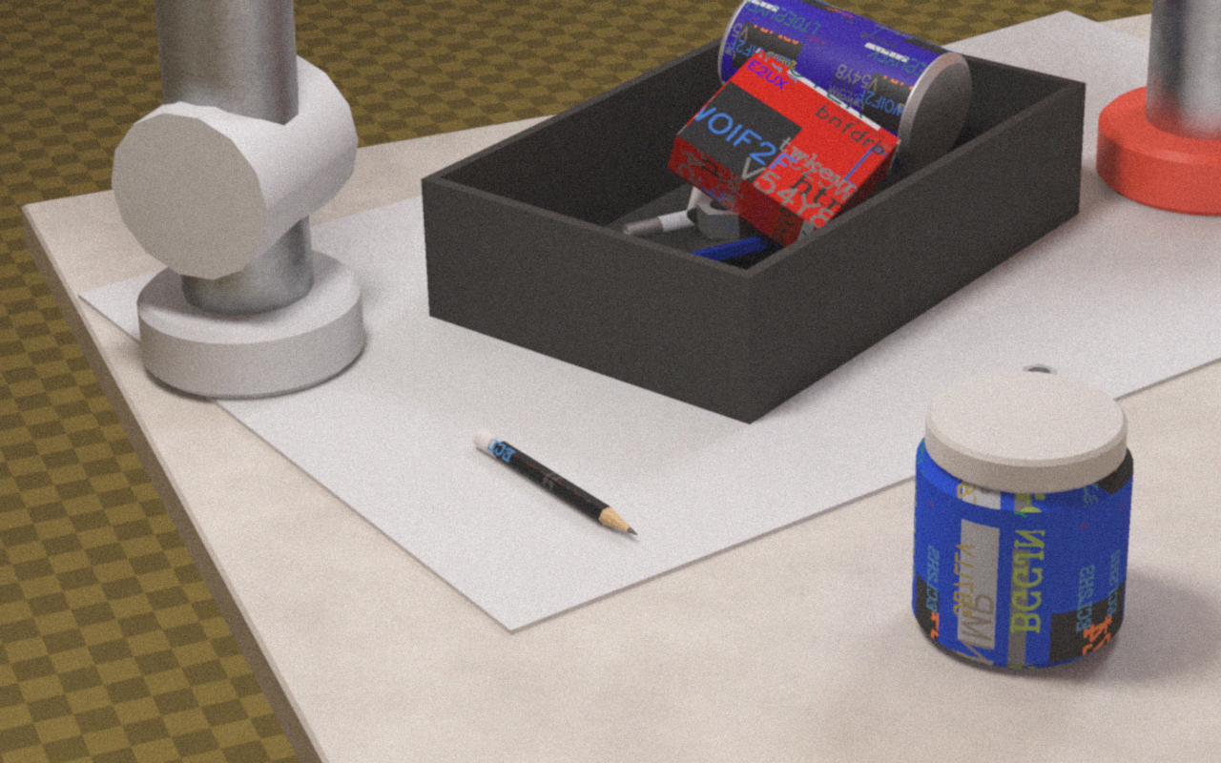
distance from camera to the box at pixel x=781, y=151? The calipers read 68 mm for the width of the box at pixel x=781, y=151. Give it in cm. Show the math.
Physical size ~ 6.8 cm (your figure)
Opposite edges: (707, 103), (858, 204)
Size in the image = sqrt((858 - 707)**2 + (204 - 103)**2) = 182 px
Focal length ~ 2800 px
Depth = focal length * physical size / size in the image = 2800 * 6.8 / 182 = 104.6 cm
